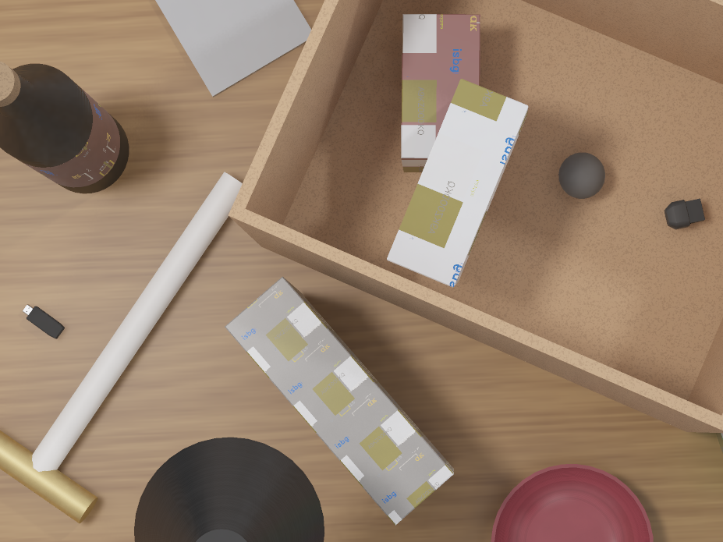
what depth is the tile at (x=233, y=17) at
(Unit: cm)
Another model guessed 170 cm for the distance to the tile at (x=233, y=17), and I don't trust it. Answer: 147.4
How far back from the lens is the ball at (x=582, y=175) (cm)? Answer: 140.7
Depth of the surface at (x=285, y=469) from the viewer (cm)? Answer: 111.8
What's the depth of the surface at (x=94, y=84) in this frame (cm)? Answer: 148
